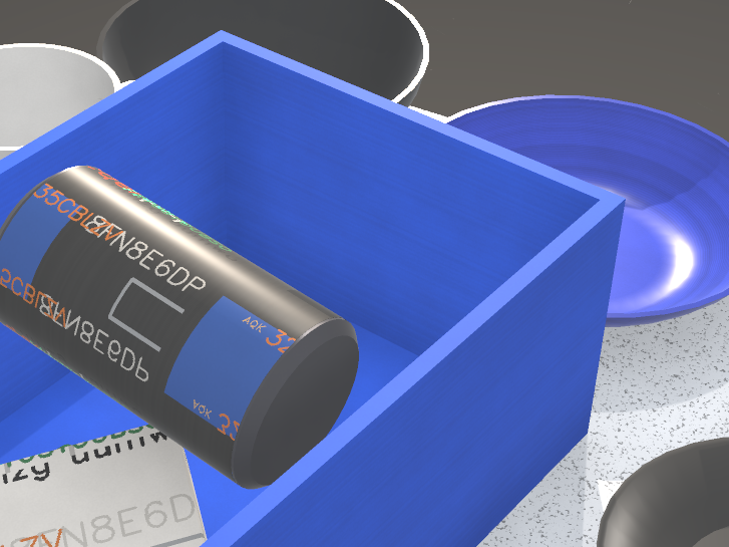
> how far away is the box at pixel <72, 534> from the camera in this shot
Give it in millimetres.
About 571 millimetres
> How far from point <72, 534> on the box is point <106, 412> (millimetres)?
About 145 millimetres
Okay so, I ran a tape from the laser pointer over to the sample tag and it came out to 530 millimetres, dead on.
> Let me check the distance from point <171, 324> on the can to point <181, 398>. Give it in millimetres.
About 24 millimetres
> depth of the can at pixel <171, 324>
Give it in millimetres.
About 553 millimetres
